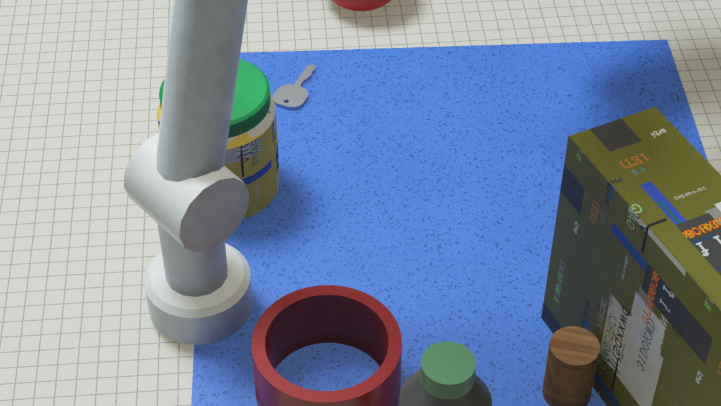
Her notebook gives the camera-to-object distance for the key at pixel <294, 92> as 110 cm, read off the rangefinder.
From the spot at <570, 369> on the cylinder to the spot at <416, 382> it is 12.4 cm.
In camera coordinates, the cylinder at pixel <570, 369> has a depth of 84.7 cm.
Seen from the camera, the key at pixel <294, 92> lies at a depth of 110 cm.
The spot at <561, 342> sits 85.7 cm from the camera.
